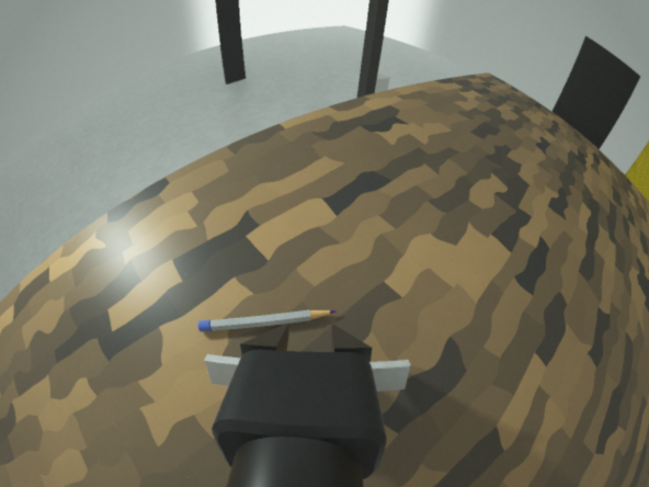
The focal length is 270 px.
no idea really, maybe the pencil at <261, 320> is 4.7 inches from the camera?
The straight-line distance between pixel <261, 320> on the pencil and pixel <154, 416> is 5.2 inches.
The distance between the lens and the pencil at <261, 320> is 8.4 inches.
